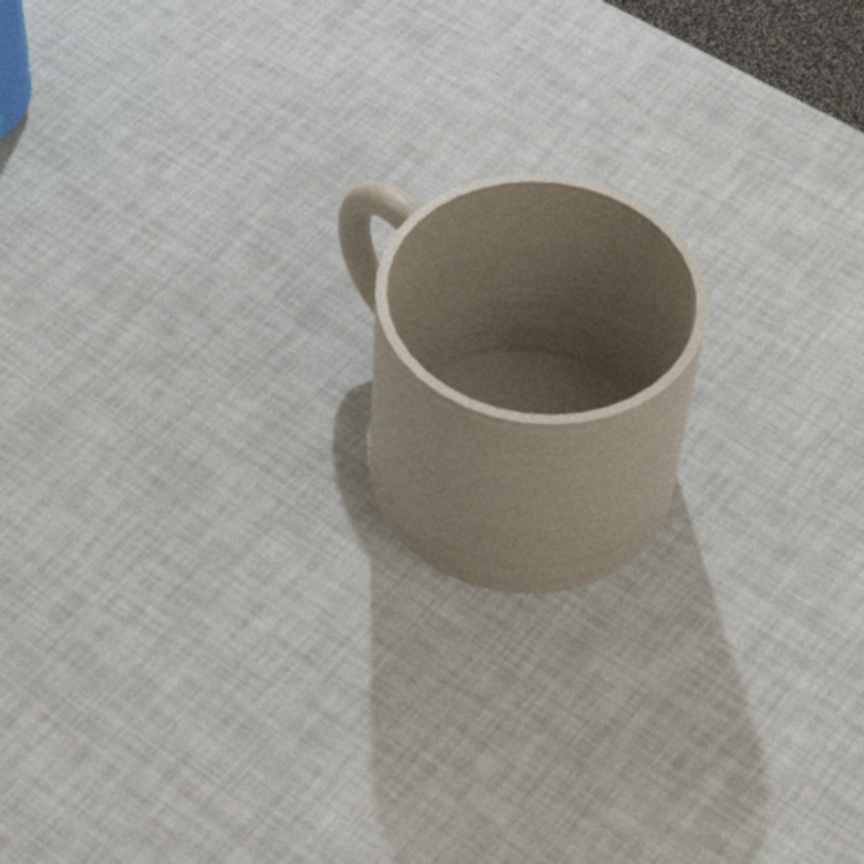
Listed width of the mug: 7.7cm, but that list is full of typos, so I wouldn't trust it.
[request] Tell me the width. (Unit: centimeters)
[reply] About 8.9cm.
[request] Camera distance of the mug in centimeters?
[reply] About 74cm.
